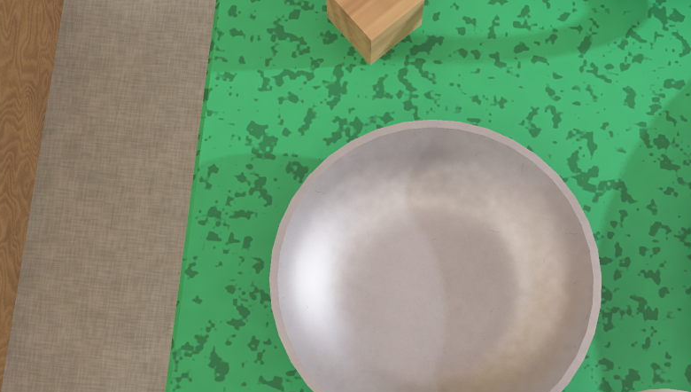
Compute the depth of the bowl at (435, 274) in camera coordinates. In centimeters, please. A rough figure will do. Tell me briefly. Its depth is about 50 cm.
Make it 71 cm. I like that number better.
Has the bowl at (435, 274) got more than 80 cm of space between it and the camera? no
